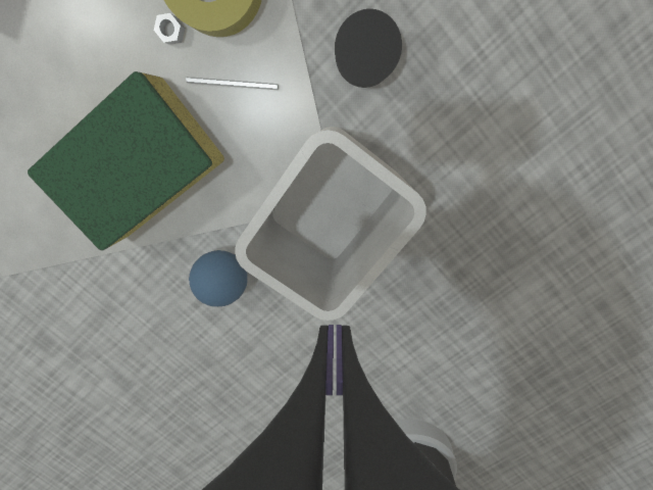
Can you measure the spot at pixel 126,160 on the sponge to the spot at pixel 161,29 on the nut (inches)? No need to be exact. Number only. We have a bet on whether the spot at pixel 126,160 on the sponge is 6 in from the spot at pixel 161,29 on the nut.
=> 4
